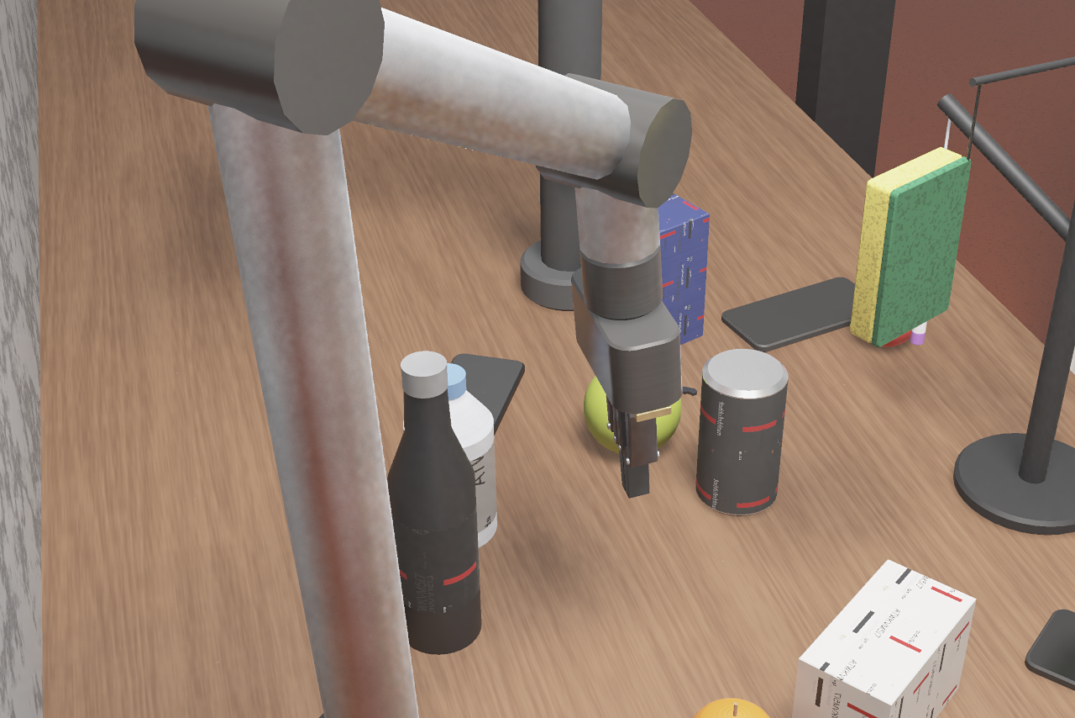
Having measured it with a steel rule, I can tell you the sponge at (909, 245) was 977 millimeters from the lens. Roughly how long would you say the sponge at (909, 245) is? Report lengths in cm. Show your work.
Distance ≈ 97.7 cm (given)
Endpoints: (893, 339), (921, 155)
Size in the image = √((921 - 893)² + (339 - 155)²) = 186 px
Focal length ≈ 1510 px
Physical size = distance × size in the image / focal length = 97.7 × 186 / 1510 = 12.0 cm
